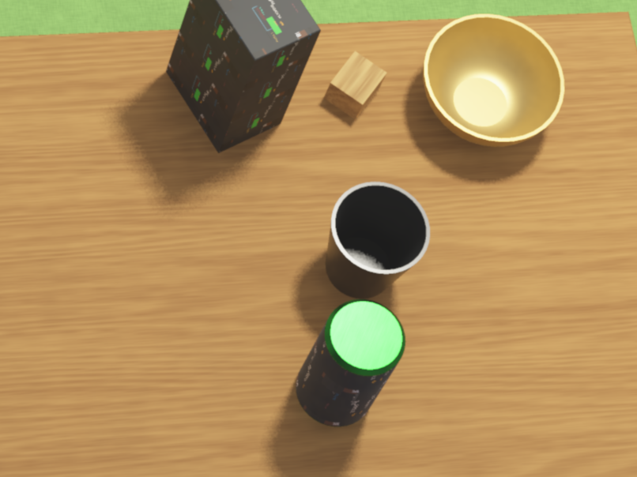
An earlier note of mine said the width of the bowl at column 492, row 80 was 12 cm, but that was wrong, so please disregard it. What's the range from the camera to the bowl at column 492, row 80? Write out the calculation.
True size ≈ 12.3 cm
Edge pixels: (424, 80), (563, 80)
Size in the image = 563 - 424 = 139 px
Focal length ≈ 2610 px
Distance = focal length * true size / size in the image = 2610 * 12.3 / 139 = 231.0 cm
